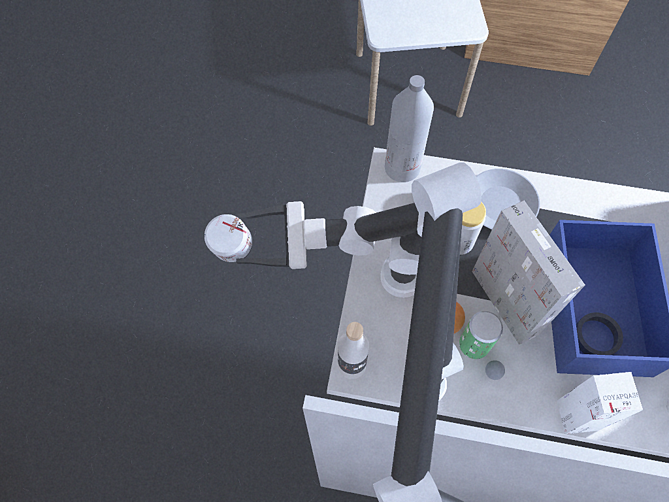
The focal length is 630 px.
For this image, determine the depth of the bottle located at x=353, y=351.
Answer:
116.8 cm
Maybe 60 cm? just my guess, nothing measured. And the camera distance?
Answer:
116.8 cm
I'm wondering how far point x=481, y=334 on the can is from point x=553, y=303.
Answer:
16.2 cm
